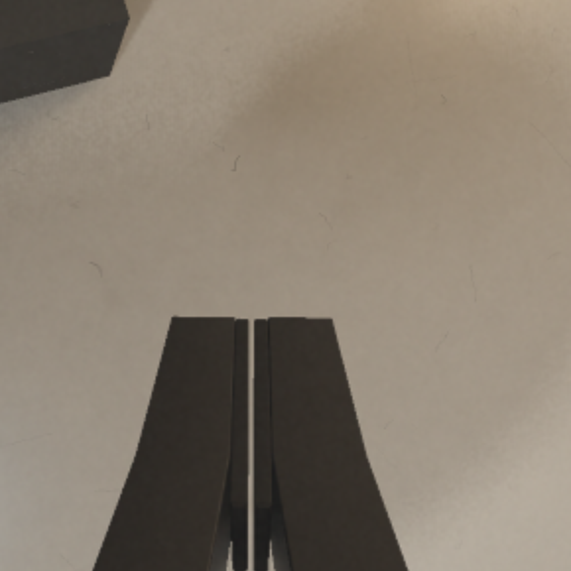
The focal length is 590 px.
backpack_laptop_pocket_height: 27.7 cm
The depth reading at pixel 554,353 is 19.7 cm.
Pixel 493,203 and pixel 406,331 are 4.6 cm apart.
